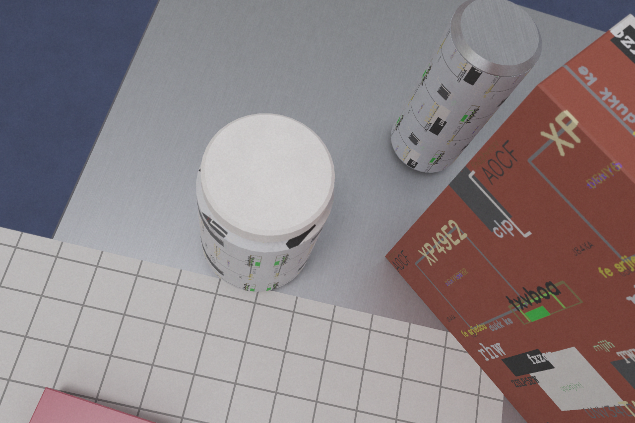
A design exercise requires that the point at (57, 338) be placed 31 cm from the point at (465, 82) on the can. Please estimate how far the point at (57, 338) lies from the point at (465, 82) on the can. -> 28.4 cm
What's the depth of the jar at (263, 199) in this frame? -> 29.2 cm
